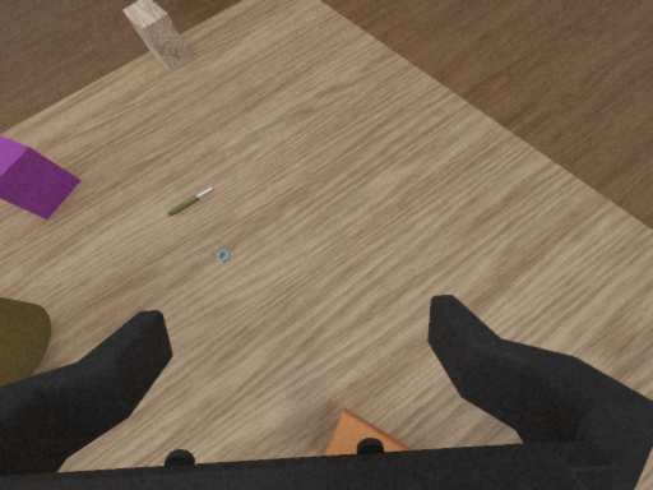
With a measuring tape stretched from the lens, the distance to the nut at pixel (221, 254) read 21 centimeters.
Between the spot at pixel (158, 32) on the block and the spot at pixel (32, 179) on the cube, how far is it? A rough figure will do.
18 centimeters
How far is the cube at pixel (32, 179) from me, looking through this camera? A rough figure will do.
23 centimeters
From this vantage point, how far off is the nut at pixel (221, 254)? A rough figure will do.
21 centimeters
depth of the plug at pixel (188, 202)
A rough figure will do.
23 centimeters
